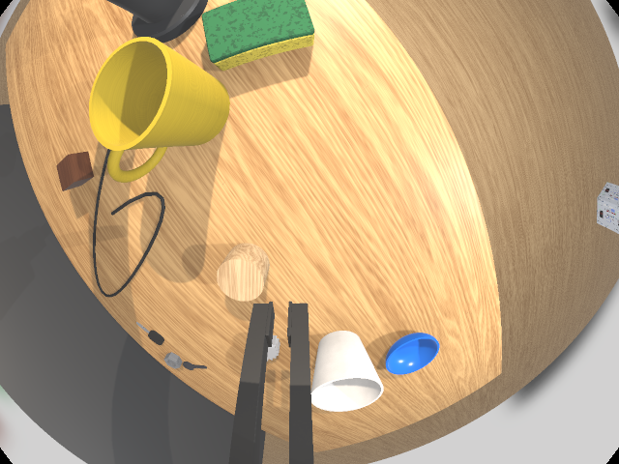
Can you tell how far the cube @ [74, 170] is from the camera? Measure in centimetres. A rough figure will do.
Along the camera's viewing axis, the cube @ [74, 170] is 17 centimetres out.
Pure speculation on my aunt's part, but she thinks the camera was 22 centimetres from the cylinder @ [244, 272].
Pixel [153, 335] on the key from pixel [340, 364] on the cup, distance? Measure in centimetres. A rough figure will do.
The Euclidean distance from pixel [153, 335] on the key to pixel [340, 364] on the cup measures 29 centimetres.
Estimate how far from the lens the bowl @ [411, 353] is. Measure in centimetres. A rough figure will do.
The camera is separated from the bowl @ [411, 353] by 30 centimetres.
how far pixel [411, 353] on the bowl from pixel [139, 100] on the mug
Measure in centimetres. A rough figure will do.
Measured in 3D, the distance from pixel [411, 353] on the bowl to pixel [139, 100] on the mug is 44 centimetres.
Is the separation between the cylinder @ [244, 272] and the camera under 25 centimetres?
Yes.
